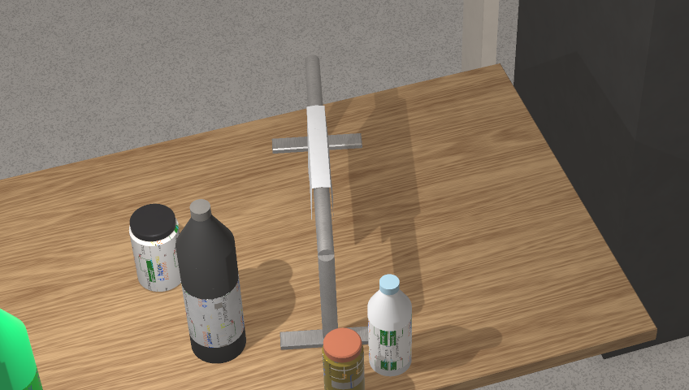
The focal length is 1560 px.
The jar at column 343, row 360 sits 2.3 m from the camera.
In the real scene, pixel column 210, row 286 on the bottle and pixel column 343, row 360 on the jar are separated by 0.23 m, point to point.
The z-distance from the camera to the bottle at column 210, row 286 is 2.32 m.
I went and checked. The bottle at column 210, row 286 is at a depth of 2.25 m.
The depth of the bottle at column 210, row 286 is 2.25 m.
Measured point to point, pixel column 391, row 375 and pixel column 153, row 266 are 0.41 m apart.
